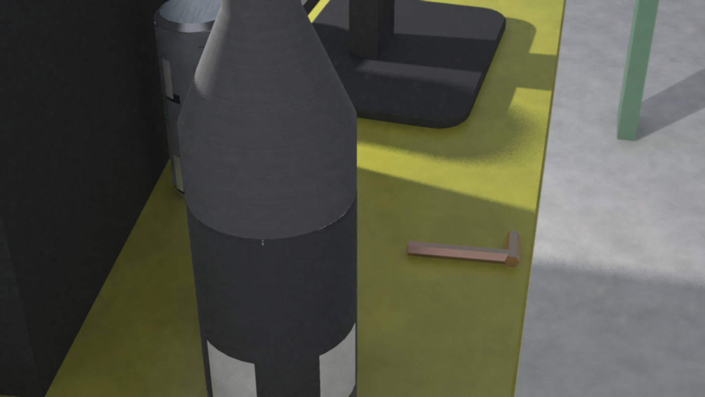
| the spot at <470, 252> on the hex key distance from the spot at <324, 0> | 42.9 cm |
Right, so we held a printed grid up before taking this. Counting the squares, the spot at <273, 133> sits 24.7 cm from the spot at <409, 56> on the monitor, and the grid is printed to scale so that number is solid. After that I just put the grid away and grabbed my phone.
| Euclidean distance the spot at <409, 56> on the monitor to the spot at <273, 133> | 24.7 cm |
